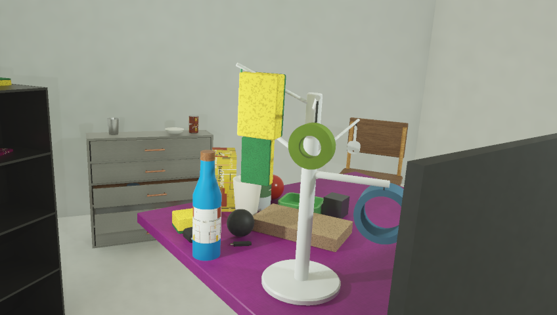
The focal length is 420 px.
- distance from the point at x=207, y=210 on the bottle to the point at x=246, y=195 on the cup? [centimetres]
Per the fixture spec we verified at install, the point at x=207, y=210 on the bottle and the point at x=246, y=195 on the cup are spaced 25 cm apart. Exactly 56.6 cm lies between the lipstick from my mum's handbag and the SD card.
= 25
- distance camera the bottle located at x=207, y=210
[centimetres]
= 94.1
